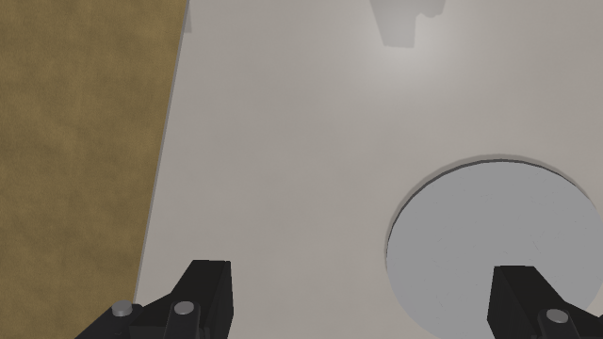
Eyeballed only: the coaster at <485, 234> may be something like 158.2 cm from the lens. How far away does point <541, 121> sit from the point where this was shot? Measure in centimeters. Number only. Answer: 23.7
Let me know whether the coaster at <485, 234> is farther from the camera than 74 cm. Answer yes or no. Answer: no
